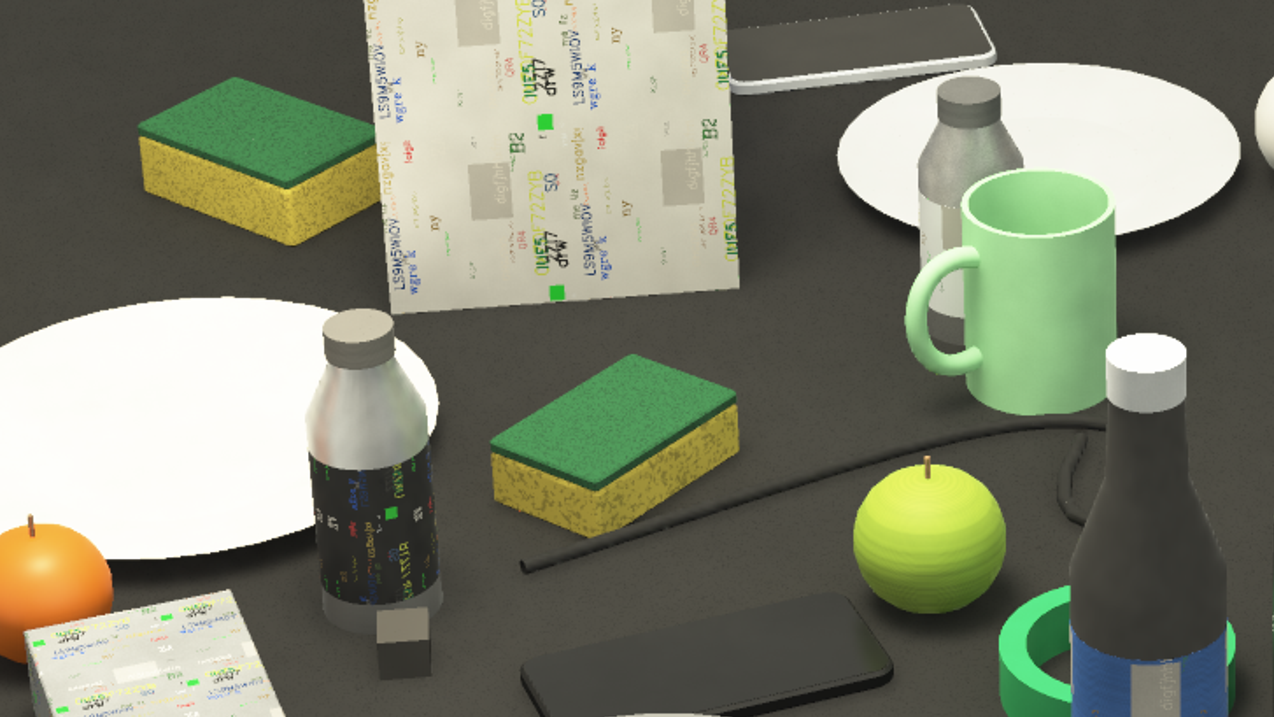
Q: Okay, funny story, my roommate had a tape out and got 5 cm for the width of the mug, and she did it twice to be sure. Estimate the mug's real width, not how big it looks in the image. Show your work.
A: Real span ≈ 5.0 cm (given)
So the width is 5.0 cm.
